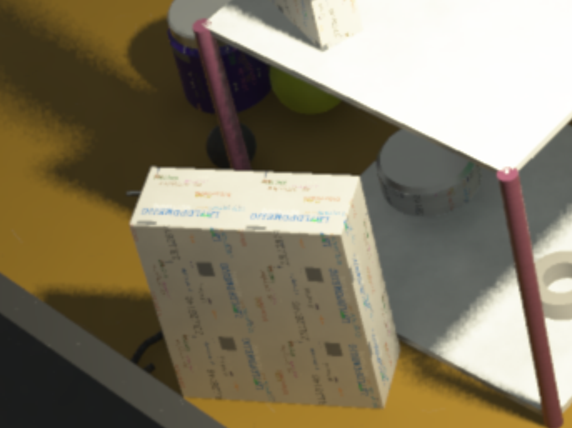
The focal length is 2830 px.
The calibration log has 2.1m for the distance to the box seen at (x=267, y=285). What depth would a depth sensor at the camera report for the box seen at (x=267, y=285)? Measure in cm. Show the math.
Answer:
Depth = 210.0 cm (given)
No estimate is needed, so the answer is 210.0 cm.
